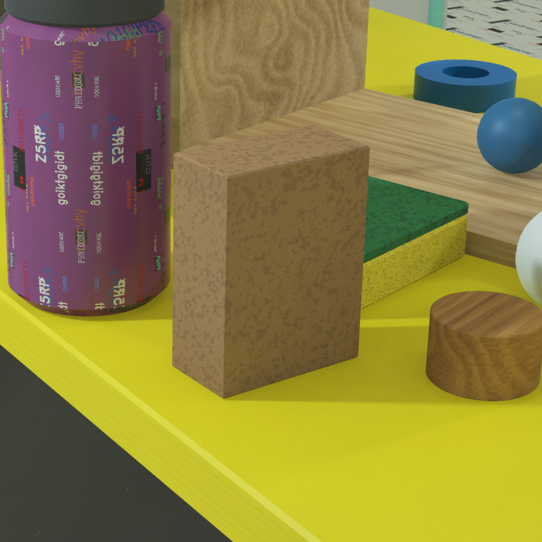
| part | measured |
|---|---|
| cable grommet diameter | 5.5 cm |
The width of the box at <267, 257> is 8.3 cm.
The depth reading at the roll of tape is 103.2 cm.
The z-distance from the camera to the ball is 85.3 cm.
